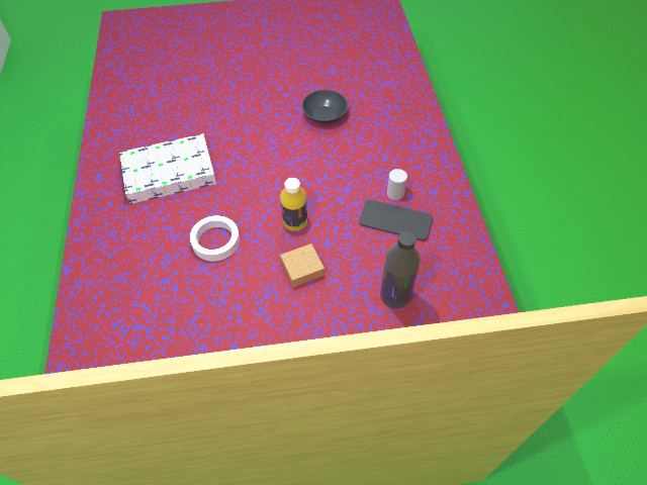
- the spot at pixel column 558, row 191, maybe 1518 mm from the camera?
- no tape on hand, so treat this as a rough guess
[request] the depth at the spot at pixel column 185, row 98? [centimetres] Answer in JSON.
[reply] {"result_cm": 145}
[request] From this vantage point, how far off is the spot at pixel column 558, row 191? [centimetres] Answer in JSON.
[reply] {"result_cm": 204.3}
